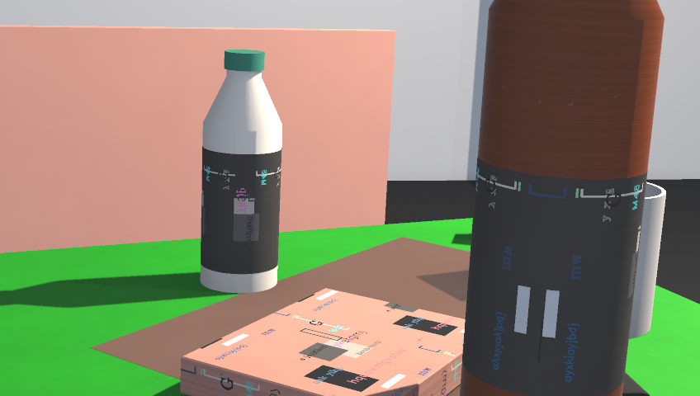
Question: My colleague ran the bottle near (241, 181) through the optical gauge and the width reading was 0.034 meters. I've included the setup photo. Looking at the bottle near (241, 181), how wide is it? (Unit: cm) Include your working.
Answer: True span = 3.4 cm (from the question)
There's nothing to calculate: the width is 3.4 cm.
